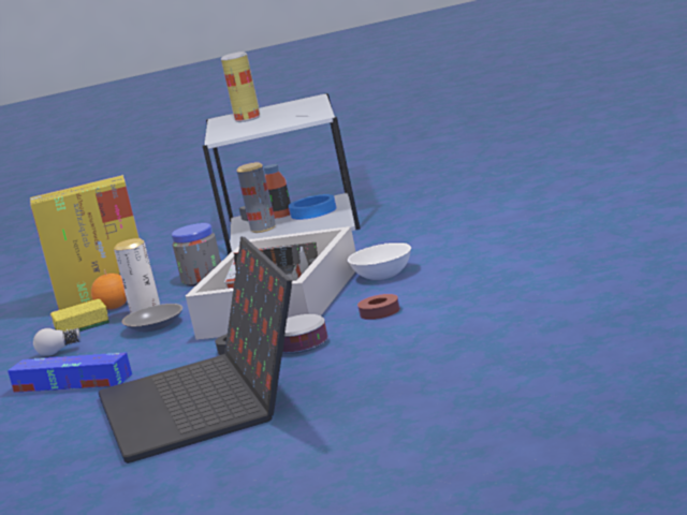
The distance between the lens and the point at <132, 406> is 212 centimeters.
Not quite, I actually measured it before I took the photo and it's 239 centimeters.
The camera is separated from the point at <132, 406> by 239 centimeters.
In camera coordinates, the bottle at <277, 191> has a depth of 343 centimeters.
